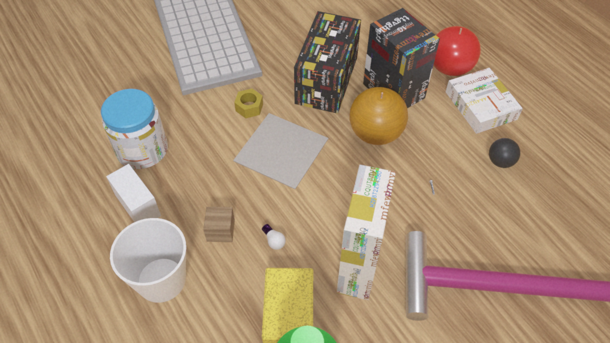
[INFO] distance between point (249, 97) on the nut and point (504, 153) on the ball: 39 centimeters
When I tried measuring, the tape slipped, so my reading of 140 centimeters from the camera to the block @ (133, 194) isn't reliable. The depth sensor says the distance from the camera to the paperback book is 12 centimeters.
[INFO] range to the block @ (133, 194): 78 centimeters
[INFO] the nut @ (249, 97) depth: 92 centimeters
